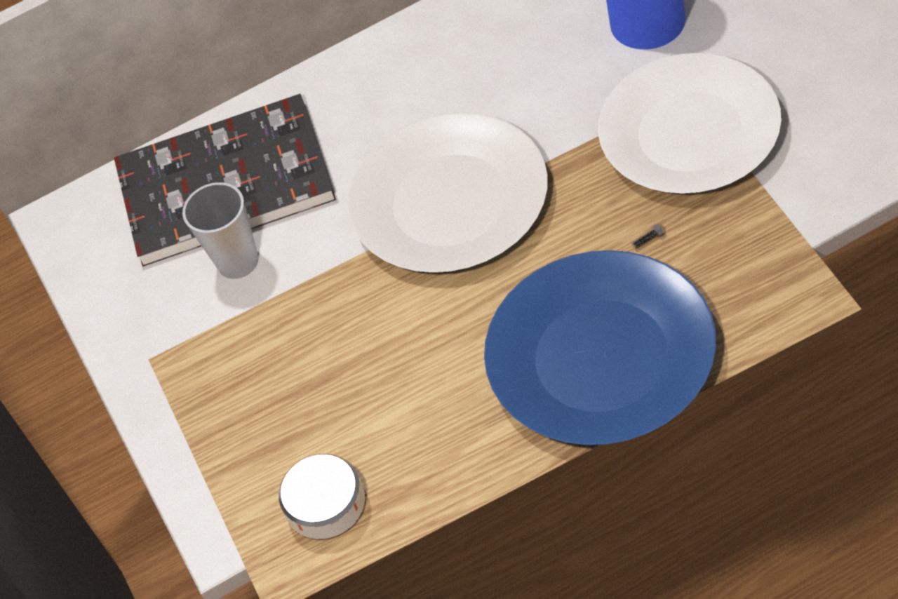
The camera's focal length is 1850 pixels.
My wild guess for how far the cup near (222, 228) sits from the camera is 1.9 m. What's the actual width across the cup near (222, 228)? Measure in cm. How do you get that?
Distance from the camera: about 203.4 cm
Opposite edges: (201, 245), (247, 215)
Apparent size = sqrt((247 - 201)^2 + (245 - 215)^2) = 55 px
Physical size = distance from the camera * apparent size / focal length = 203.4 * 55 / 1850 = 6.0 cm
